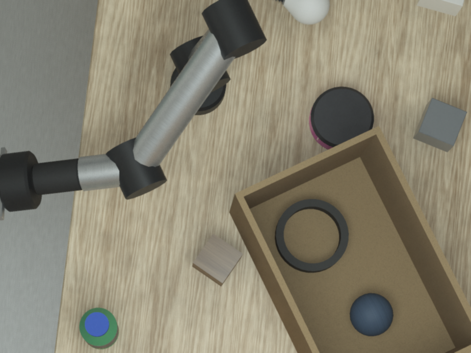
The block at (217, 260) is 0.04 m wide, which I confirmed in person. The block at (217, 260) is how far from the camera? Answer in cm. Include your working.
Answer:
Real size = 4.0 cm (from the question)
Edge pixels: (202, 249), (232, 270)
Apparent size = √((232 - 202)² + (270 - 249)²) = 37 px
Focal length ≈ 1620 px
Distance = focal length × real size / apparent size = 1620 × 4.0 / 37 = 175.1 cm
